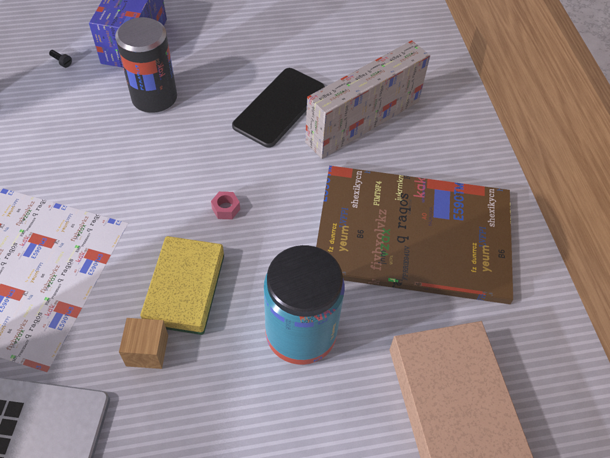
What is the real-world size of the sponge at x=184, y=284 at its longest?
0.113 m
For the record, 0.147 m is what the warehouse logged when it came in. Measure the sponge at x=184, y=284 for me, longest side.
0.147 m
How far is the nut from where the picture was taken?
1.127 m
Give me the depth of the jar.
0.841 m
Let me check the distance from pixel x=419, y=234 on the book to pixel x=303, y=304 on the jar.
0.328 m
